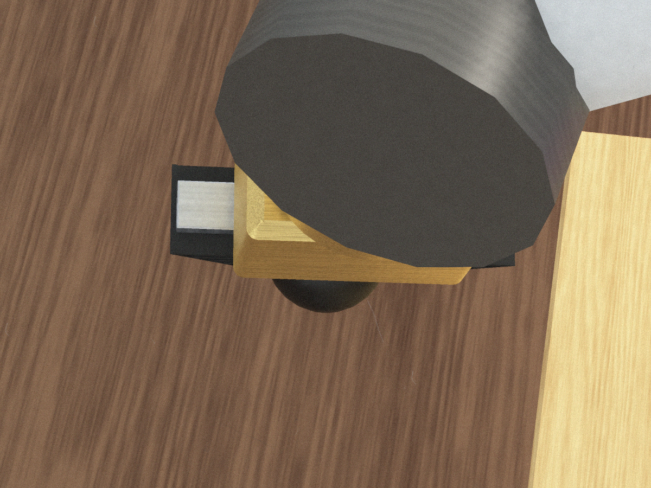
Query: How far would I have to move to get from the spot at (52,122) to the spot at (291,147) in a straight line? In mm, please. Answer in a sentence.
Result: The direct distance between the spot at (52,122) and the spot at (291,147) works out to 1440mm.
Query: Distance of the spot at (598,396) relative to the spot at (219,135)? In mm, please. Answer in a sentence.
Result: The direct distance between the spot at (219,135) and the spot at (598,396) works out to 1042mm.
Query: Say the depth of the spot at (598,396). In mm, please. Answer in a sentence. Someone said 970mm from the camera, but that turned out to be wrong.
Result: The z-distance from the camera to the spot at (598,396) is 892mm.
